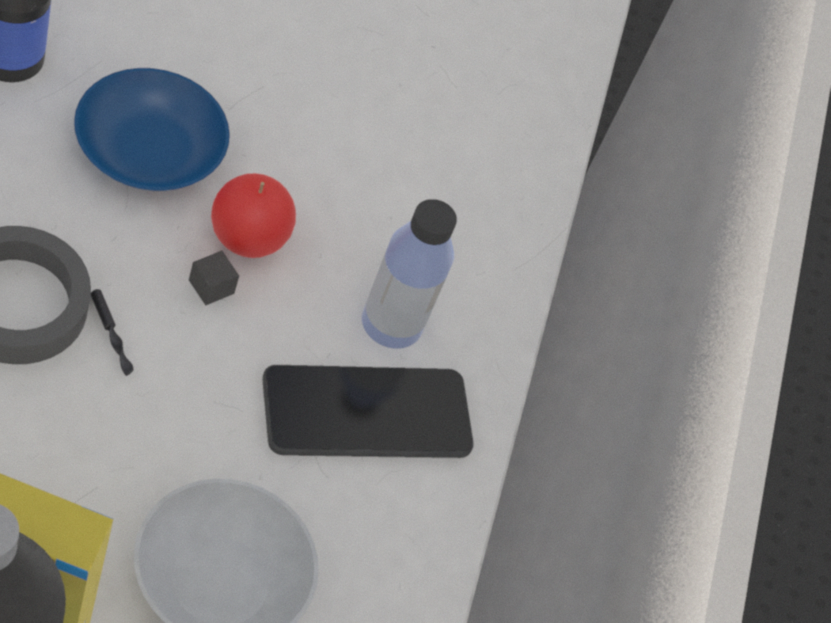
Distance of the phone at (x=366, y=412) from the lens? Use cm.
134 centimeters
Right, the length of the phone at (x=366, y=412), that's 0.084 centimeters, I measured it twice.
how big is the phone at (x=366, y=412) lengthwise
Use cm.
It looks closer to 15 centimeters, so I'd double-check that 0.084 centimeters.
